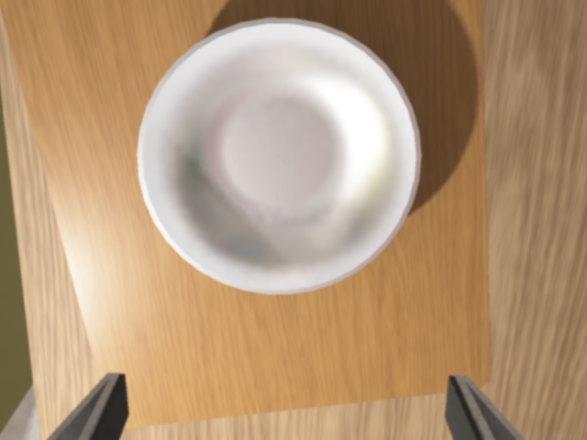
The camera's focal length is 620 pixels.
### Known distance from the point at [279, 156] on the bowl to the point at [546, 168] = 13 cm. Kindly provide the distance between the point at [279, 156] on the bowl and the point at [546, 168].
13 cm.

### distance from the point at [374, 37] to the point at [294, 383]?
18.7 cm.

